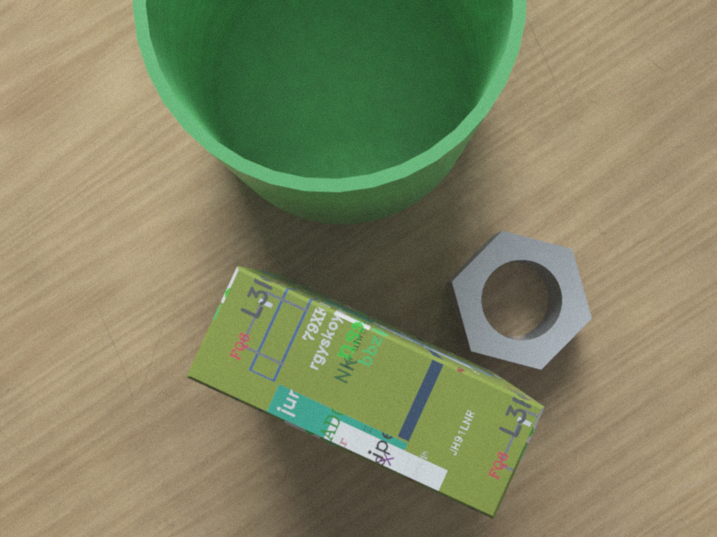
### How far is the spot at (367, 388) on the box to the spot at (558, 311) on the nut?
about 0.091 m

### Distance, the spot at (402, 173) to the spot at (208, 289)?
about 0.115 m

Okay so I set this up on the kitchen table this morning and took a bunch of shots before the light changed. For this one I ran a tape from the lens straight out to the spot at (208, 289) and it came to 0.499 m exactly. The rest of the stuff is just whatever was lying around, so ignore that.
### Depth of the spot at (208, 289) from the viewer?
0.499 m

